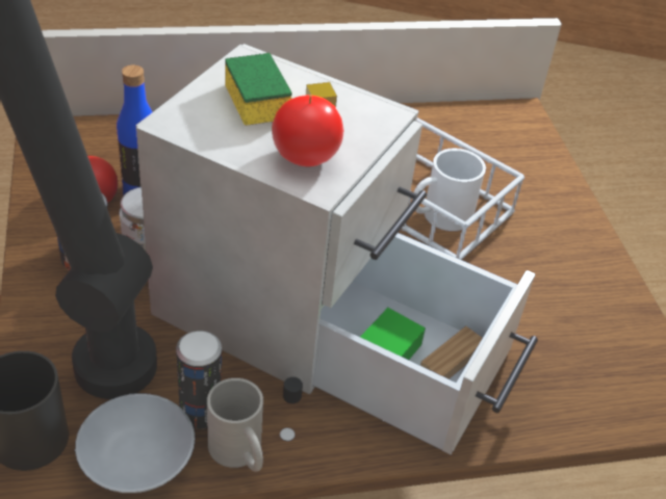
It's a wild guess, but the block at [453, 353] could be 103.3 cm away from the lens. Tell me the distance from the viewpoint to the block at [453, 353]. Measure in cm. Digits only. 125.5
